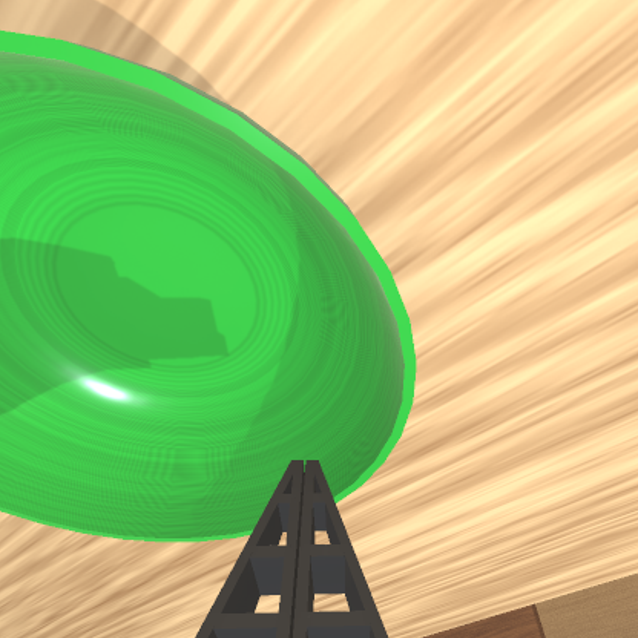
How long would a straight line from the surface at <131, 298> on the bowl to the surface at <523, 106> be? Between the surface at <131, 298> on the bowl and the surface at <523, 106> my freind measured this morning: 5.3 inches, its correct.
5.3 inches.
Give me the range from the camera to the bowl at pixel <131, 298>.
6.1 inches.
